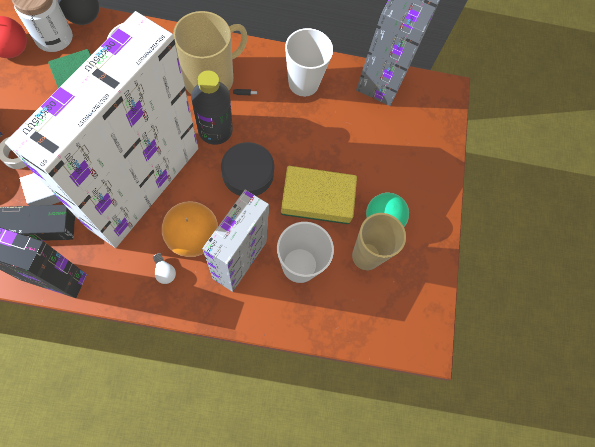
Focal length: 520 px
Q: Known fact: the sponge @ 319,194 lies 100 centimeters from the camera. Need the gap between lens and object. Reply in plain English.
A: The camera is 100 centimeters from the sponge @ 319,194.
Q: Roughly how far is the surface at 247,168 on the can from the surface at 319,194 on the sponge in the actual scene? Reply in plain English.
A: Straight line: 14.8 centimeters.
